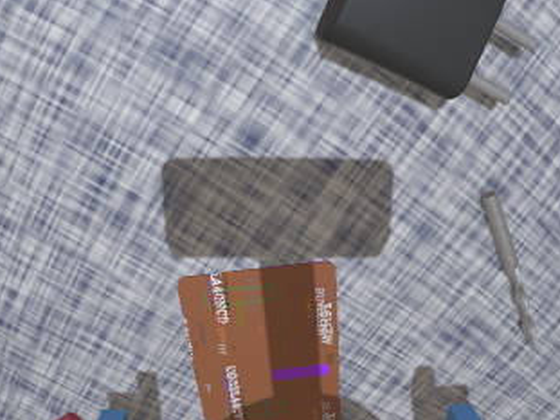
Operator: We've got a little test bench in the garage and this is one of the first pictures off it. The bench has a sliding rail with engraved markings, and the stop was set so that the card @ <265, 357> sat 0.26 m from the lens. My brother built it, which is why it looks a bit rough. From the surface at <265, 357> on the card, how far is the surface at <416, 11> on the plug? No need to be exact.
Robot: 0.18 m
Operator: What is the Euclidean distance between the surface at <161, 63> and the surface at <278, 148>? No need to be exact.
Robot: 0.06 m
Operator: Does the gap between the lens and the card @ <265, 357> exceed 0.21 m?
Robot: Yes
